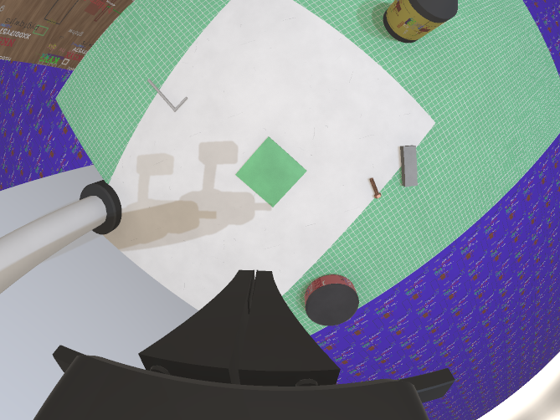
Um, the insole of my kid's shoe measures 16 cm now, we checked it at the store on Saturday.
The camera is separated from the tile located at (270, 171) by 34.1 cm.
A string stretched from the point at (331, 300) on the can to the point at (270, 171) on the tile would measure 20.9 cm.
